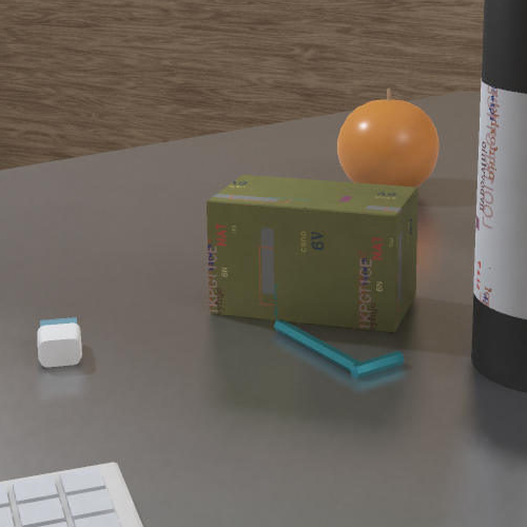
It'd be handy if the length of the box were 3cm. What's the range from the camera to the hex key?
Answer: 62.6cm
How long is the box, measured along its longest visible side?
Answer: 12.5cm
